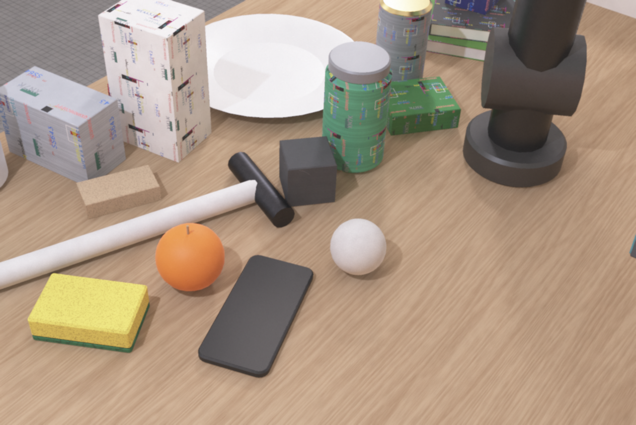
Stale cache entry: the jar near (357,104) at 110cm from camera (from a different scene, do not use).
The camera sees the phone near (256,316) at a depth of 81.1cm.
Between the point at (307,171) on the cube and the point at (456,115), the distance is 24.3cm.
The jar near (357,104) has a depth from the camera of 92.3cm.
